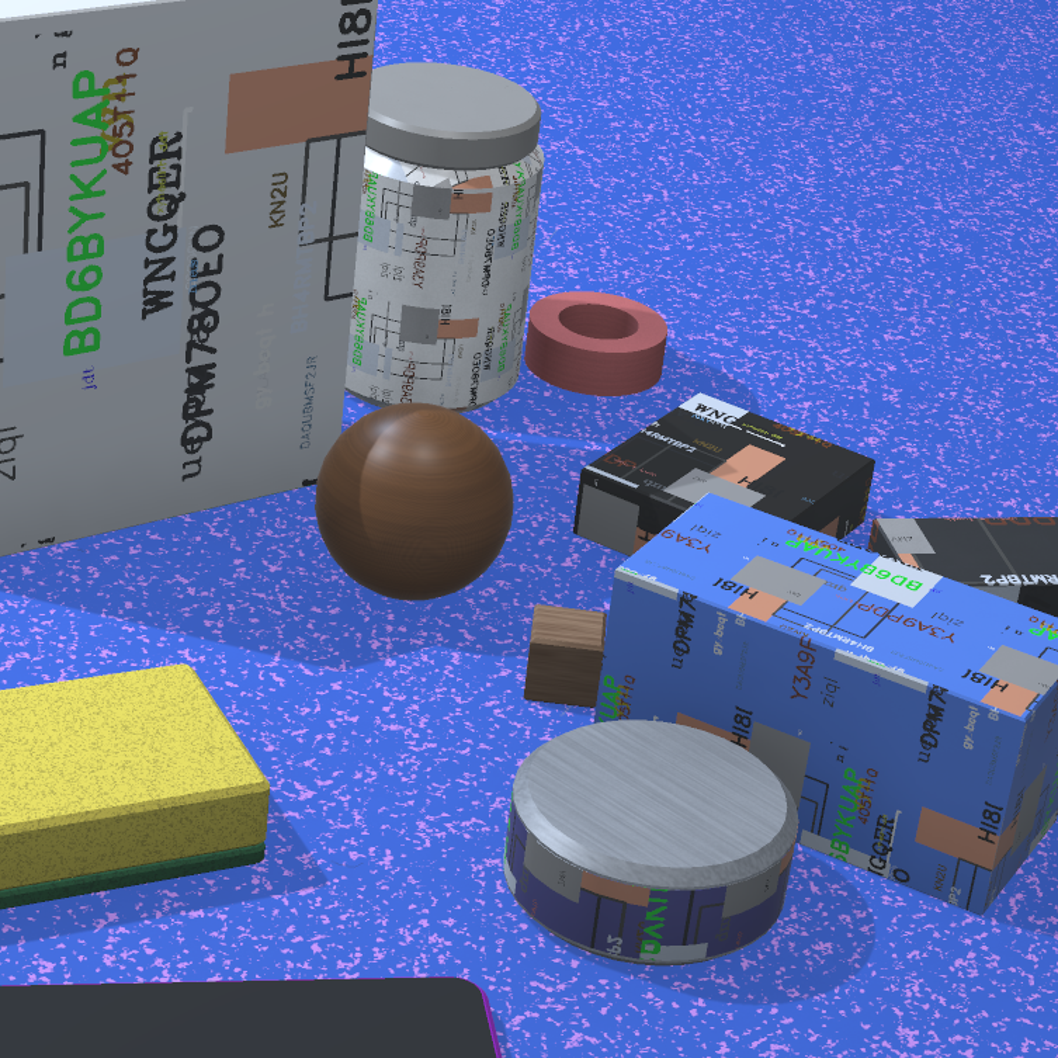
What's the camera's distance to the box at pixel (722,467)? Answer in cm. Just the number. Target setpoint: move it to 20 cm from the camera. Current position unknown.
111
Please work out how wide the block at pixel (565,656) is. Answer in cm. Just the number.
2.4
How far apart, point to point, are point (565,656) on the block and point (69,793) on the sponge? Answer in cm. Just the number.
18.4
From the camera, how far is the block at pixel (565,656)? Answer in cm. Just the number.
99.9
